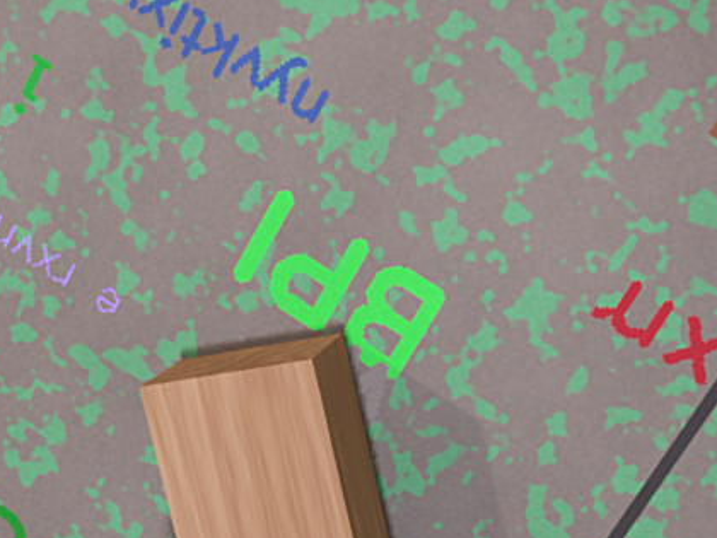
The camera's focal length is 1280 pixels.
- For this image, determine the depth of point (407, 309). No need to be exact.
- Looks like 6 inches.
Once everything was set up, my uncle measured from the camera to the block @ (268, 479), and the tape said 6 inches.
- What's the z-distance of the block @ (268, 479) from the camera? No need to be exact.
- The camera is 6 inches from the block @ (268, 479).
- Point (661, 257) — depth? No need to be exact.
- That's 6 inches.
